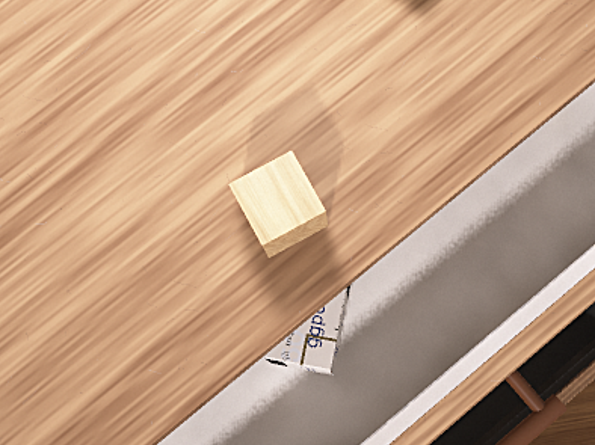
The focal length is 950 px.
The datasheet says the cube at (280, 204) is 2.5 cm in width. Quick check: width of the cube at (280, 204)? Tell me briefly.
2.5 cm wide.
